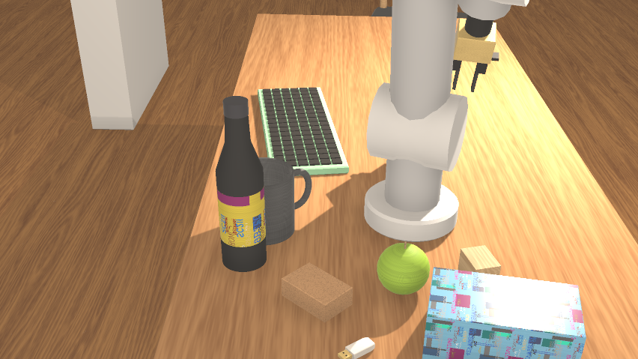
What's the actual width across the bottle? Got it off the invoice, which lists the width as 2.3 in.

2.3 in.

